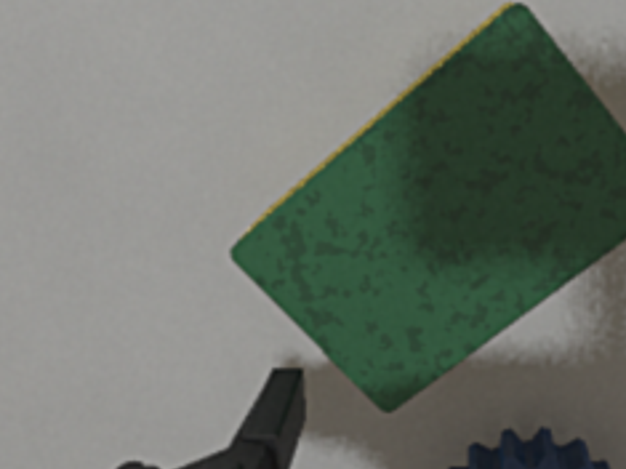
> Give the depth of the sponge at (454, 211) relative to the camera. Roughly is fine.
6 inches
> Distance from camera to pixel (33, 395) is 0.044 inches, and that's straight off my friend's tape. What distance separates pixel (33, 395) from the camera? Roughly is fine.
It looks closer to 9 inches, so I'd double-check that 0.044 inches.
